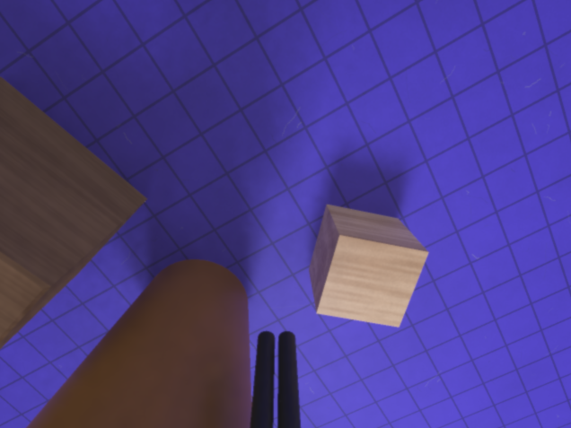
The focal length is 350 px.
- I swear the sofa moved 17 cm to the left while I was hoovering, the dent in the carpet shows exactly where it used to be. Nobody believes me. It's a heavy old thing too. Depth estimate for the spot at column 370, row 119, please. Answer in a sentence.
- It's 13.6 cm away.
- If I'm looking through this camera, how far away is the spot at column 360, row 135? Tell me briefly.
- About 13.8 cm from the camera.
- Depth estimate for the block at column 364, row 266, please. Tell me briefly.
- Roughly 12.2 cm.
